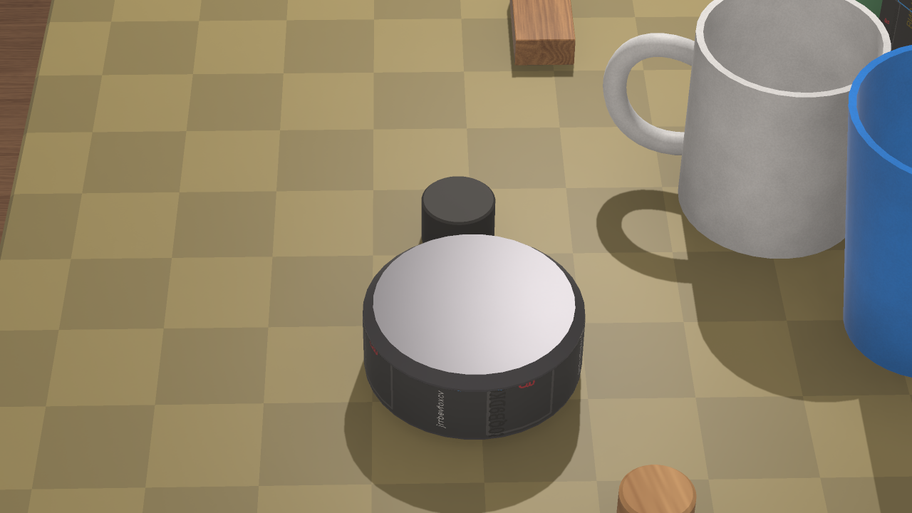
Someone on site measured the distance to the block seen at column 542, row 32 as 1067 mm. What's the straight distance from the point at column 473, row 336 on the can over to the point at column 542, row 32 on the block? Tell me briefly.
259 mm
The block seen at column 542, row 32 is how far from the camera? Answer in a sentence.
The depth is 1067 mm.
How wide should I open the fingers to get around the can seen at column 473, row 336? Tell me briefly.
96 mm wide.
